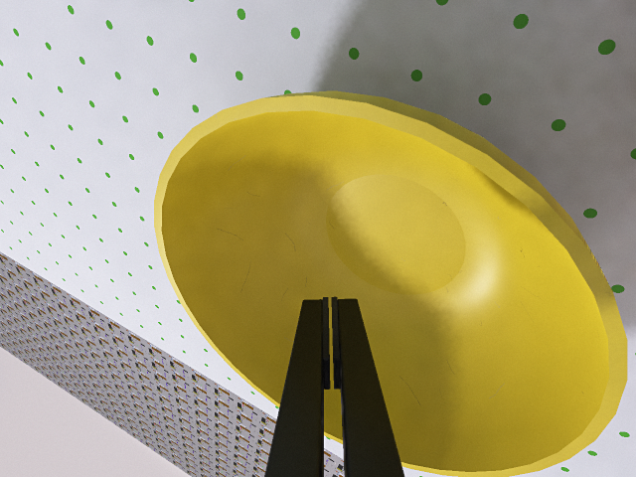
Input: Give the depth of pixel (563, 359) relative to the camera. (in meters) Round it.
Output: 0.11
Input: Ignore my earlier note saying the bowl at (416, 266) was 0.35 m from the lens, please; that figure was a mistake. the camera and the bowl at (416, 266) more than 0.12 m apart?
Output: Yes.
